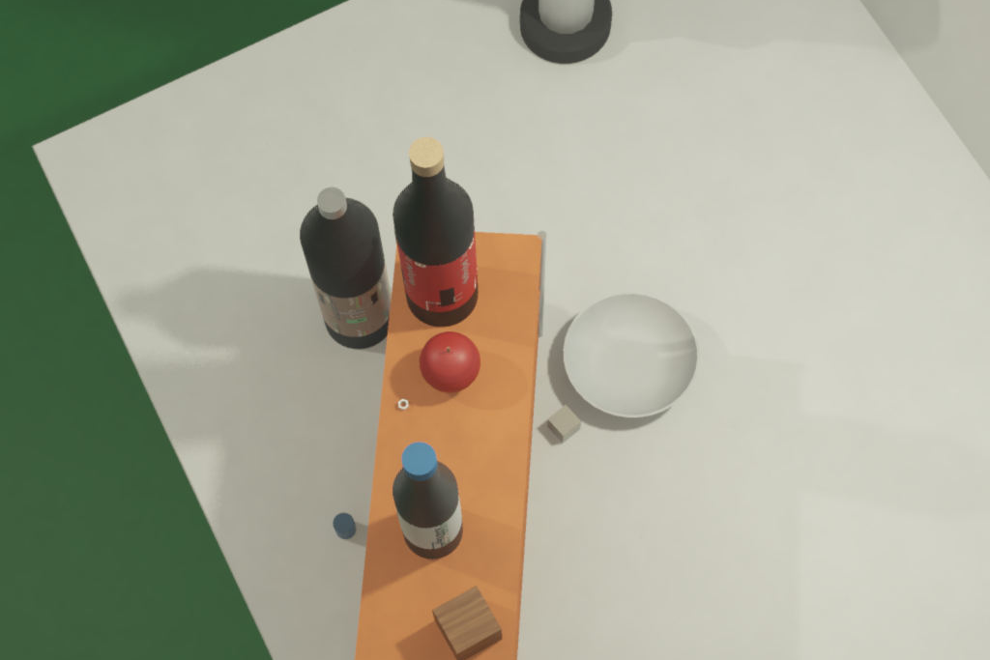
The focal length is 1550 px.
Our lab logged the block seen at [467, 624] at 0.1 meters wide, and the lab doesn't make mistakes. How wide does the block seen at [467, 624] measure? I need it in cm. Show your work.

Physical span = 10.0 cm (as stated)
There's nothing to calculate: the width is 10.0 cm.
